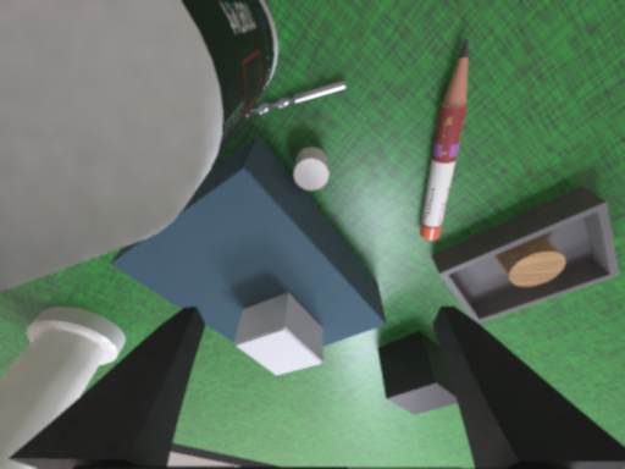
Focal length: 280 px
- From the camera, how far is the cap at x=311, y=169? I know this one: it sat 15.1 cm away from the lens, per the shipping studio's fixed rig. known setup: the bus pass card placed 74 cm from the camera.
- 15.1 cm
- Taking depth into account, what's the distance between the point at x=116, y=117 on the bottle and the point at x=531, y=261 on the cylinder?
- ~22.1 cm
